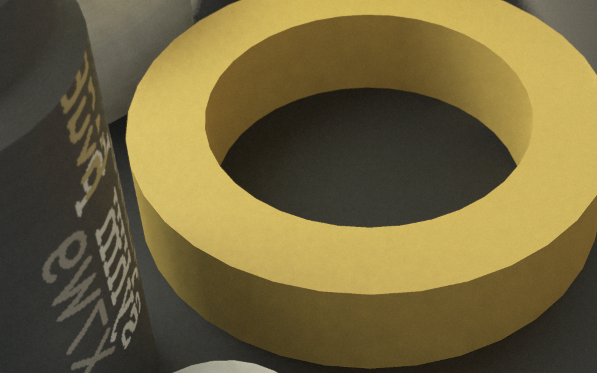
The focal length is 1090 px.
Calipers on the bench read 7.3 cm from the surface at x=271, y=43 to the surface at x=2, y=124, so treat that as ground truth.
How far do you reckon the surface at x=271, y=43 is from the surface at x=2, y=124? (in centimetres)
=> It's 7.3 cm, as stated.
